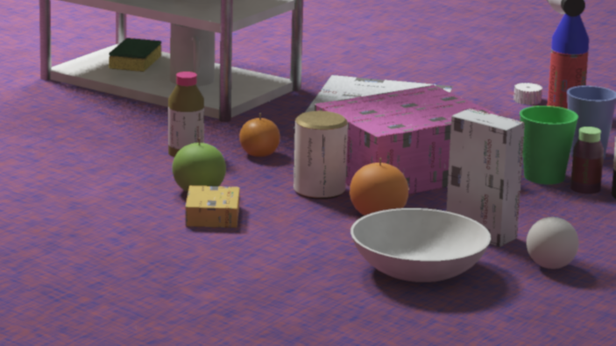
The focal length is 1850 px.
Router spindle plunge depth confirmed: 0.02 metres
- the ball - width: 0.07 metres.
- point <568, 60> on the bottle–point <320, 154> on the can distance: 0.56 metres.
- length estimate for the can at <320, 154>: 0.12 metres.
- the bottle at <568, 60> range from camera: 2.95 metres.
